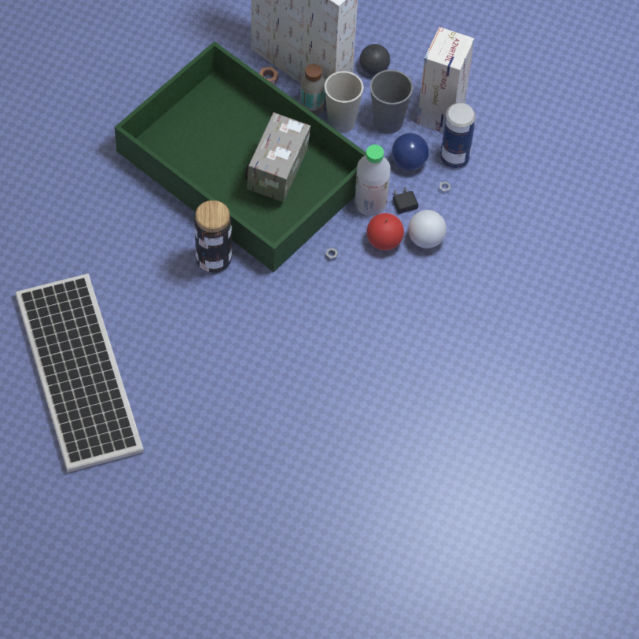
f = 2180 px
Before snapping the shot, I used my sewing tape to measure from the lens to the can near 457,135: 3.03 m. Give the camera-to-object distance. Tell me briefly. According to the information above, 3.03 m.
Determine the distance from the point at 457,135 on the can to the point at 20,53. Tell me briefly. It comes to 0.66 m.
